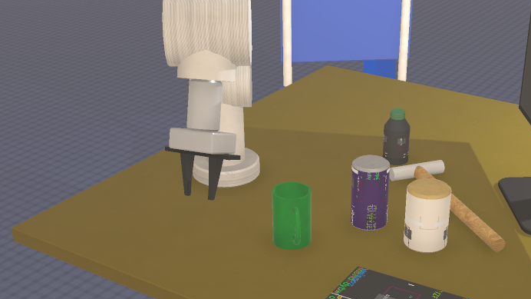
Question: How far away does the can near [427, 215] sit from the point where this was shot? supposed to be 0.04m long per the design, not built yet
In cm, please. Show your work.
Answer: True span ~ 12.6 cm
Endpoints: (424, 253), (430, 179)
Apparent span = sqrt((430 - 424)**2 + (253 - 179)**2) = 74 px
Focal length ~ 870 px
Distance = focal length * true span / apparent span = 870 * 12.6 / 74 = 148.1 cm
